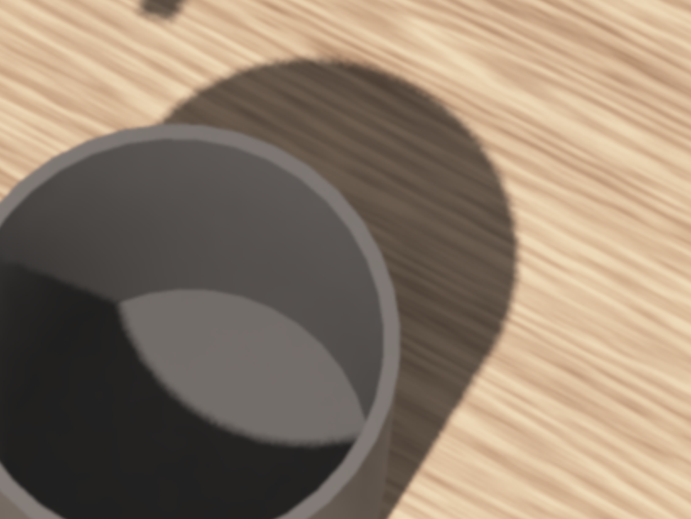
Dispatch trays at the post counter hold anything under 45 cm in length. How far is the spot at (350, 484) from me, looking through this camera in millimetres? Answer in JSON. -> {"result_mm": 613}
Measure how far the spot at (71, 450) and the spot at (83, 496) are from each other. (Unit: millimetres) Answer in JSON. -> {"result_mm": 10}
